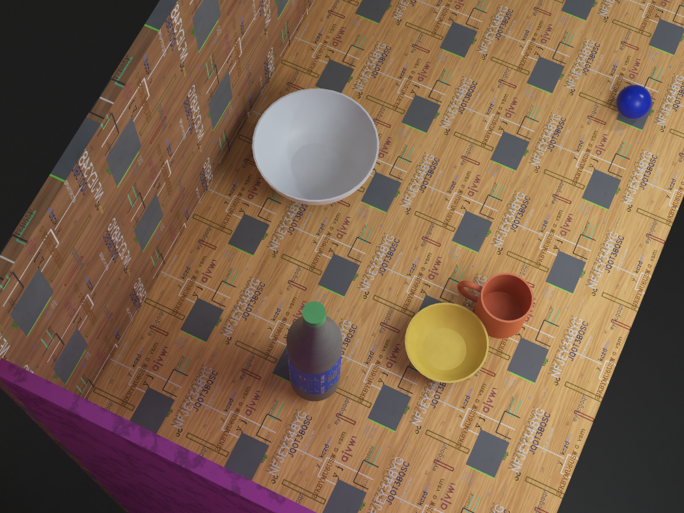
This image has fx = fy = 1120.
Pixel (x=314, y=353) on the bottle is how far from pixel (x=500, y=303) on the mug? around 1.3 feet
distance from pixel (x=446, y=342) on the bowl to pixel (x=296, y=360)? around 1 foot
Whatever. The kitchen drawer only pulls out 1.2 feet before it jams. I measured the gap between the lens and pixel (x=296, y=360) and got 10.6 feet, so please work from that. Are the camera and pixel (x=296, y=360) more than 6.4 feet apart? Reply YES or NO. YES
